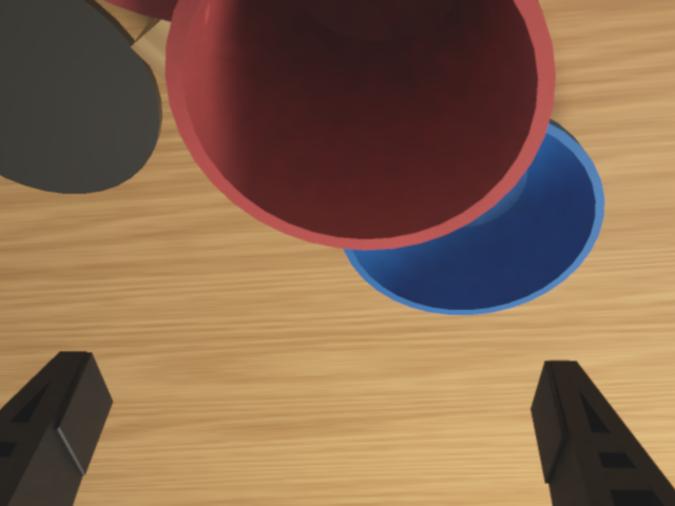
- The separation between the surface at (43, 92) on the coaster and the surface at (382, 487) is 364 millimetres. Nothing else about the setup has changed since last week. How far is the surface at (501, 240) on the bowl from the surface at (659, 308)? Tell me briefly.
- Straight line: 112 millimetres.
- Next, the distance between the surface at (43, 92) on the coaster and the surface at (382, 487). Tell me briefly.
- It's 364 millimetres, as stated.
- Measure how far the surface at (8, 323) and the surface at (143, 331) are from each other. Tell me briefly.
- It comes to 79 millimetres.
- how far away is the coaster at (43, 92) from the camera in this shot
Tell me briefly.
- The depth is 280 millimetres.
